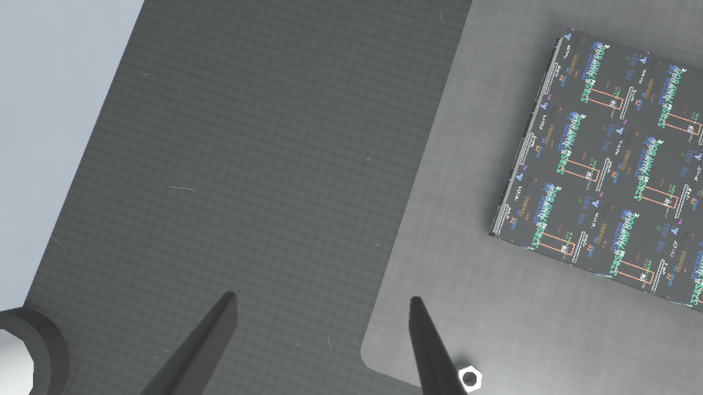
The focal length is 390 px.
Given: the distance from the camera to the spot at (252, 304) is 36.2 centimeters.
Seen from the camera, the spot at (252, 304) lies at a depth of 36.2 centimeters.
